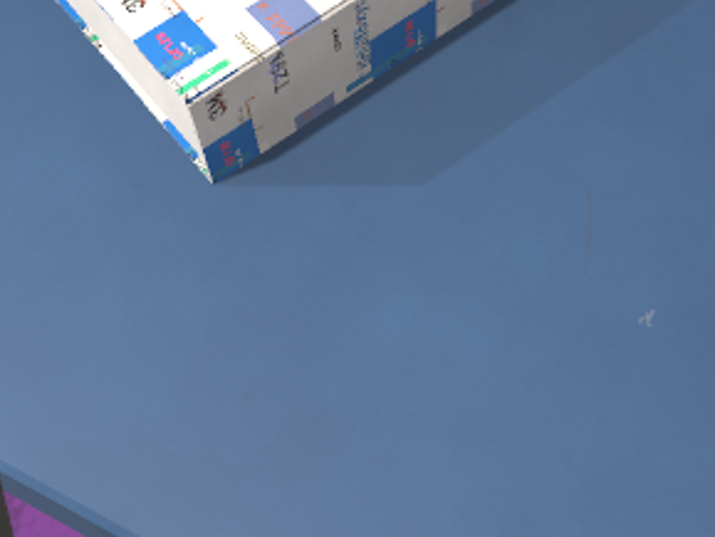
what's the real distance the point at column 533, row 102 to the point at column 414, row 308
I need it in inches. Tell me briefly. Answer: About 2.5 inches, straight-line.
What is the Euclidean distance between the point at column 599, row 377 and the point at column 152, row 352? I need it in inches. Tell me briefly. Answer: Approximately 4 inches.
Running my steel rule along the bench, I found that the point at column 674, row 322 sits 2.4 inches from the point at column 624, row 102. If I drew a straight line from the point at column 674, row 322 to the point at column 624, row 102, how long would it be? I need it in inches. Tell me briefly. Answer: 2.4 inches
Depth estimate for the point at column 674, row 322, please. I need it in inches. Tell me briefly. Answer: The camera is 10.6 inches from the point at column 674, row 322.
